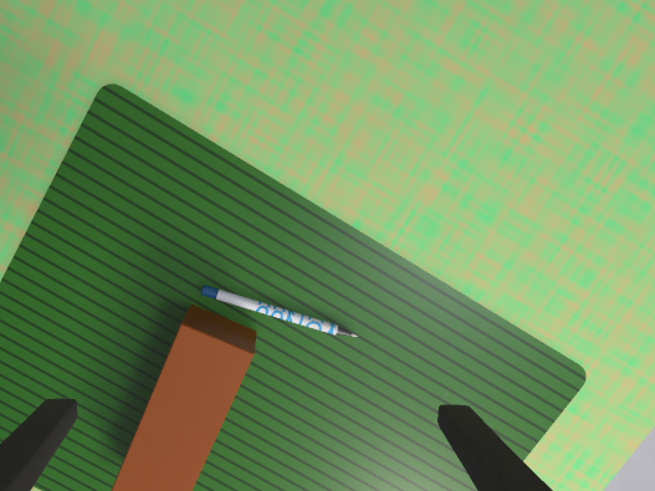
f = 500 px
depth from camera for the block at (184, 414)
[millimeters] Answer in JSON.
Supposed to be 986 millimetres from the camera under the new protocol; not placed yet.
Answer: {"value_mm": 307}
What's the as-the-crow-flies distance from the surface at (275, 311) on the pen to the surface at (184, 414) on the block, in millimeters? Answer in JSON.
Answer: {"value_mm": 88}
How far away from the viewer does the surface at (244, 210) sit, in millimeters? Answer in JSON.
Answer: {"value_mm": 327}
